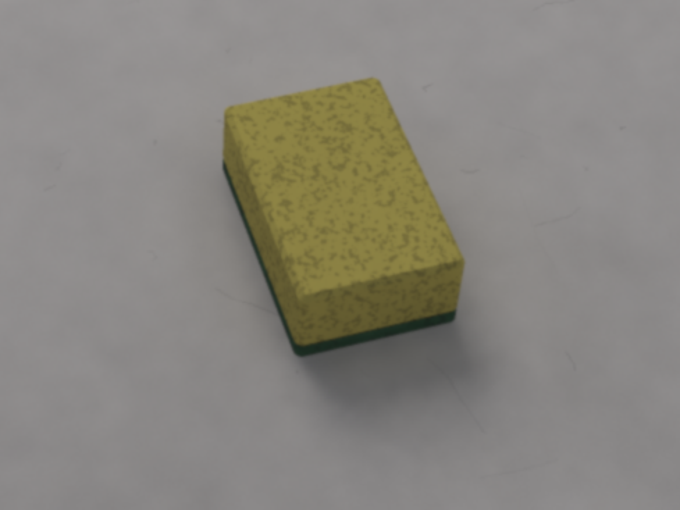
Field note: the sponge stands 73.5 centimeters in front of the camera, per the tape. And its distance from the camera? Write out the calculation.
Depth ≈ 73.5 cm, as given
No estimate is needed, so the answer is 73.5 cm.
